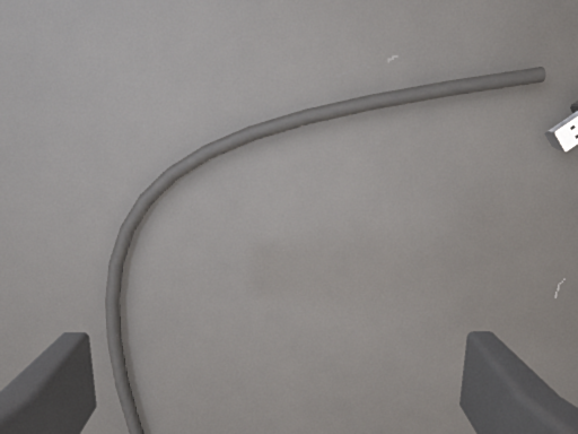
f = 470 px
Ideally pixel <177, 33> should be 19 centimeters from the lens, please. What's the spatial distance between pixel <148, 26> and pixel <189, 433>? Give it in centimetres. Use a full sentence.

A straight line from pixel <148, 26> to pixel <189, 433> would be 15.5 centimetres long.

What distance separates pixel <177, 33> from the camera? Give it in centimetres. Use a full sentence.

The depth of pixel <177, 33> is 15.5 centimetres.

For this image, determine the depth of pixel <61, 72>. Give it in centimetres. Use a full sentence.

Relative to the camera, pixel <61, 72> sits at a depth of 15.7 centimetres.

